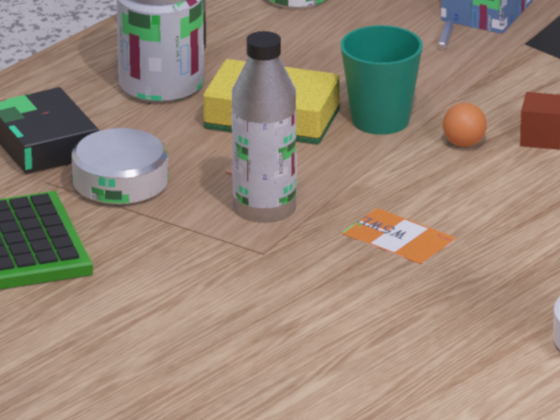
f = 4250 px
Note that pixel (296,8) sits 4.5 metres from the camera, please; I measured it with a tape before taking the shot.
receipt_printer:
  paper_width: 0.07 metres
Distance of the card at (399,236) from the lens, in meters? 4.1
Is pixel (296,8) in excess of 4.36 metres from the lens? Yes
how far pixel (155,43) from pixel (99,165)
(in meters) 0.2
